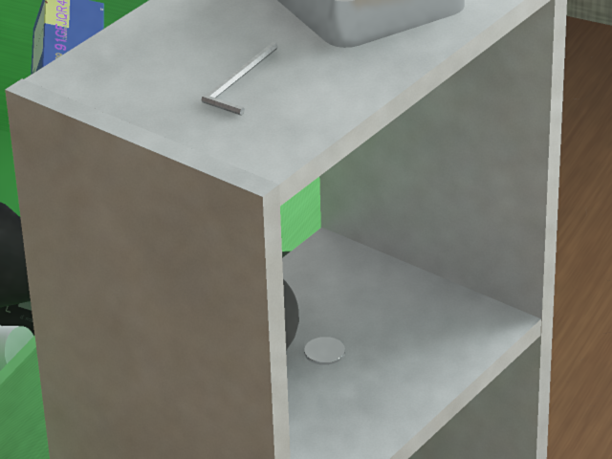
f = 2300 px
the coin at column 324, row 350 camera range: 128 cm.
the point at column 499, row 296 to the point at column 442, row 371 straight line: 7 cm.
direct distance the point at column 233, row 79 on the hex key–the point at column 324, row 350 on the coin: 23 cm.
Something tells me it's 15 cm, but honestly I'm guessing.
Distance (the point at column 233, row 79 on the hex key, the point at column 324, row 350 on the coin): 23 cm.
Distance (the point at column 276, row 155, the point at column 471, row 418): 38 cm.
